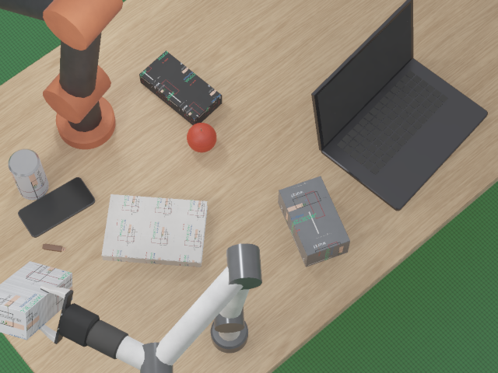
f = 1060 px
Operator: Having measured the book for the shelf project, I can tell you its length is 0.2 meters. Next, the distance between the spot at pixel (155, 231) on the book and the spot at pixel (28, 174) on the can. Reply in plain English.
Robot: 0.3 meters
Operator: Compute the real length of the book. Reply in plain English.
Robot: 0.2 meters.
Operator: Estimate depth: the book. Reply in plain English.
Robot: It's 2.2 meters away.
